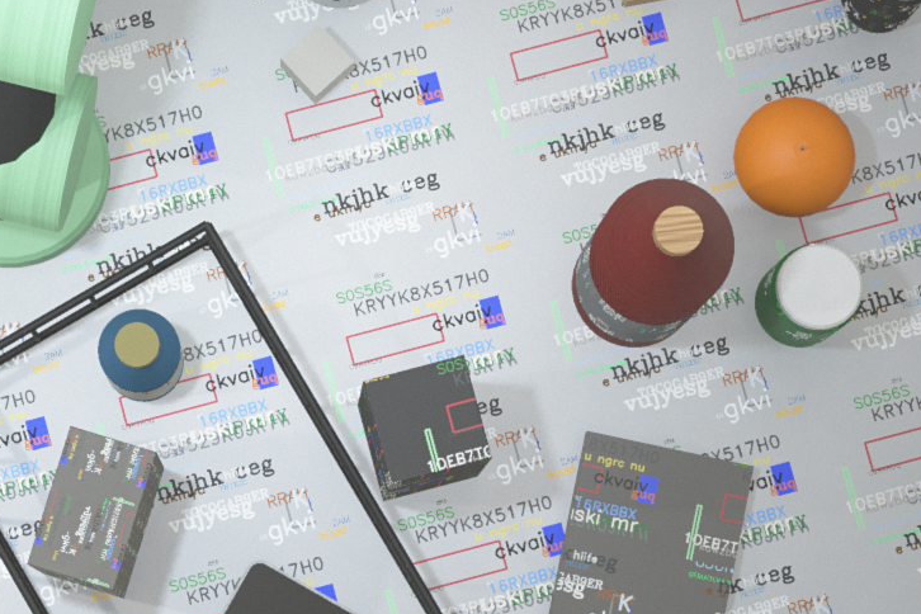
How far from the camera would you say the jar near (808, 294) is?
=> approximately 2.55 metres
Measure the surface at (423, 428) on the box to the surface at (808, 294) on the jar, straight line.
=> approximately 0.29 metres
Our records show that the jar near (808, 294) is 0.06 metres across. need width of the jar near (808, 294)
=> 0.06 metres
